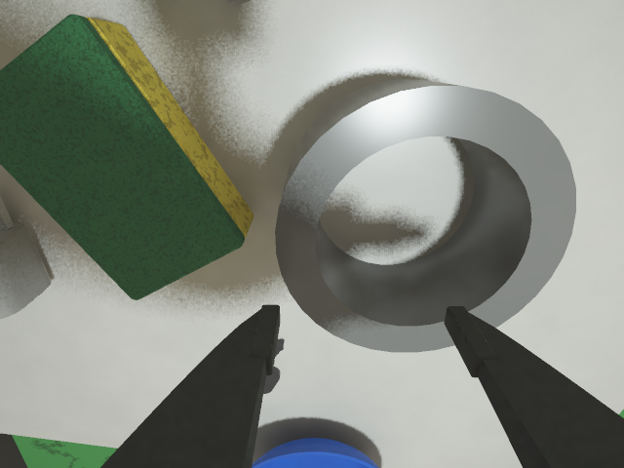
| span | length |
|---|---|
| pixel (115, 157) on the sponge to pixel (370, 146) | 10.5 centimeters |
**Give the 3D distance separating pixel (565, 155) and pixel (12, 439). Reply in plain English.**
218 centimeters

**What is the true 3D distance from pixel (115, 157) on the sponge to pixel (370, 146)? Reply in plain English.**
That's given as 10.5 centimeters.

